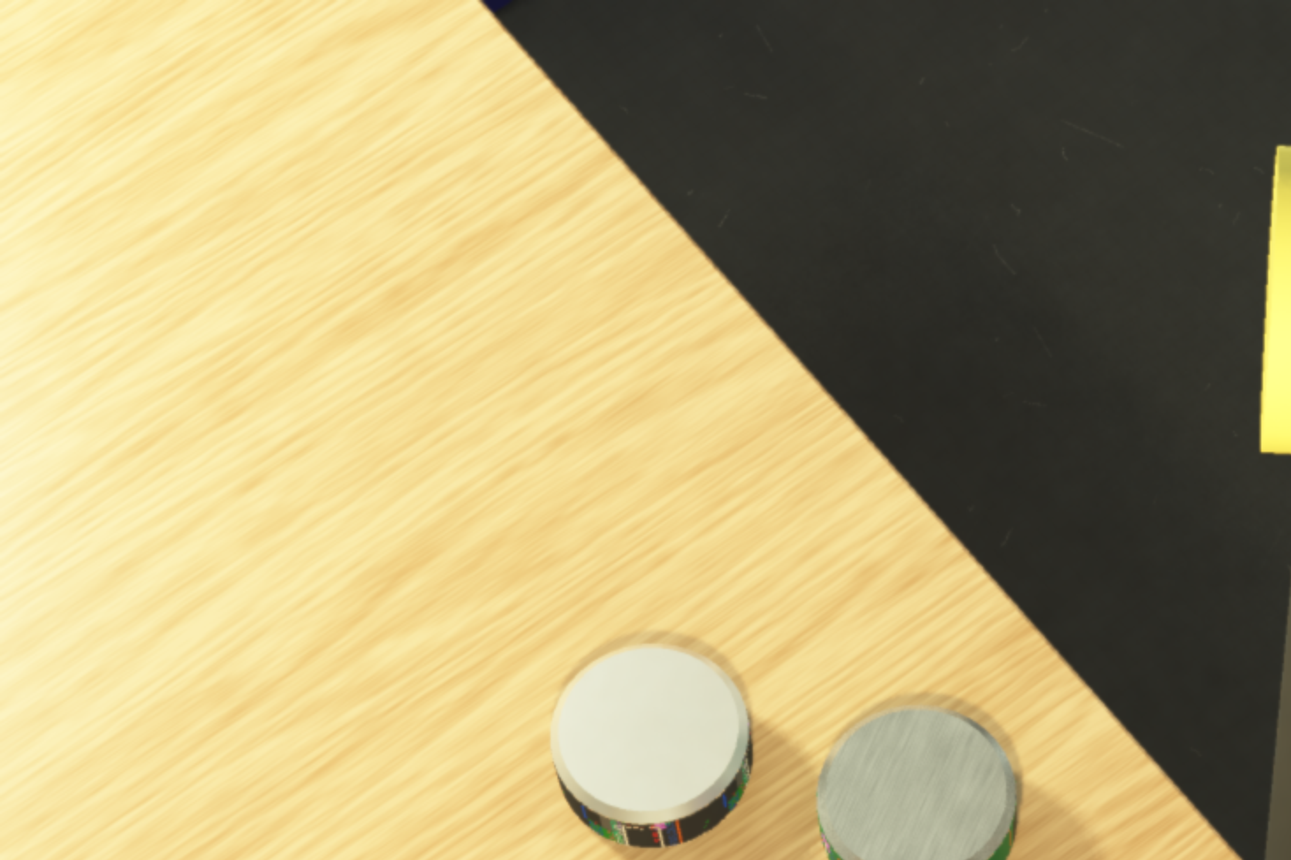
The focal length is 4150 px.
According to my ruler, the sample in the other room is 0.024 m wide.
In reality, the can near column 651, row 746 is 0.08 m wide.
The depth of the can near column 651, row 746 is 1.77 m.
